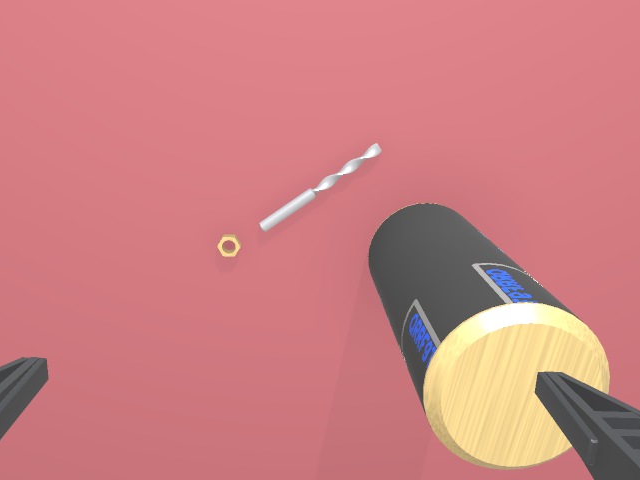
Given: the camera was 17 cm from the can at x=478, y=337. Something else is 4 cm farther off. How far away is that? That would be 21 cm.
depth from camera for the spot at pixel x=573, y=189 The camera is 30.1 cm from the spot at pixel x=573, y=189.
